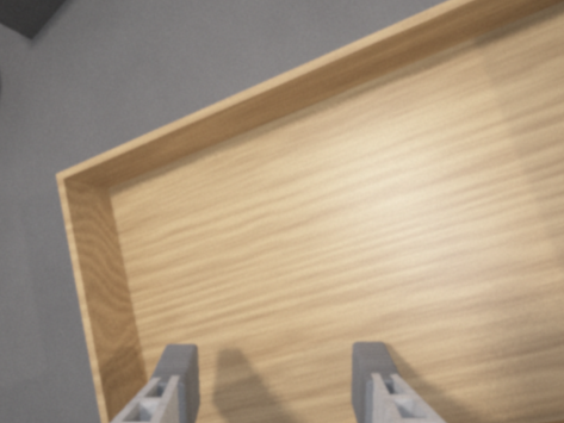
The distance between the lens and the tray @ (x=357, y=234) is 14.6 cm.
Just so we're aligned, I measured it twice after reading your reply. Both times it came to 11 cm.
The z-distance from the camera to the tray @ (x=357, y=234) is 11 cm.
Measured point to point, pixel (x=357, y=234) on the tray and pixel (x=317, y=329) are 2.4 cm apart.
